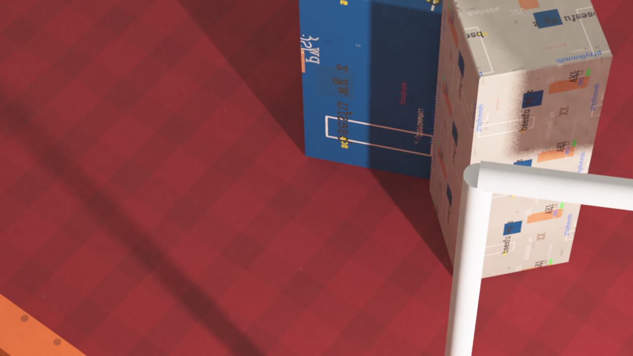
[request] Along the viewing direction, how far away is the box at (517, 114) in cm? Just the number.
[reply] 84
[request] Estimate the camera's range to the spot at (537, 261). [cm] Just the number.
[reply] 97.3
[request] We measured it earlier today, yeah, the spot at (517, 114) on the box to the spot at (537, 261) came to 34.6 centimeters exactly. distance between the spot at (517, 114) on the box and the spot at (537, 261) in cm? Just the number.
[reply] 34.6
